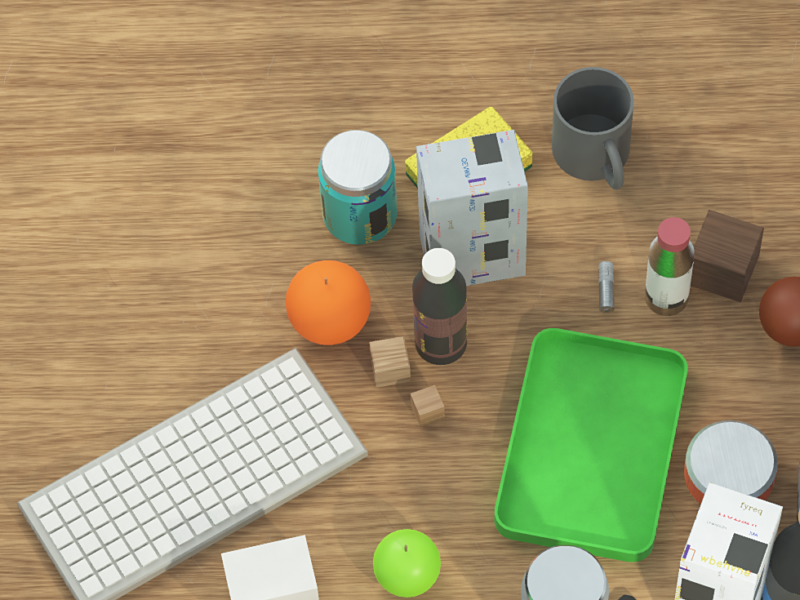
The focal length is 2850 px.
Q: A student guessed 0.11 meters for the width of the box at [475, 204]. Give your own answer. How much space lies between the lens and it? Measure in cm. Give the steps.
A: Actual span ≈ 10.6 cm
Edges: (419, 219), (527, 201)
Span in the image = √((527 − 419)² + (219 − 201)²) = 109 px
Distance from the camera = focal length × actual span ÷ span in the image = 2850 × 10.6 ÷ 109 = 277.2 cm
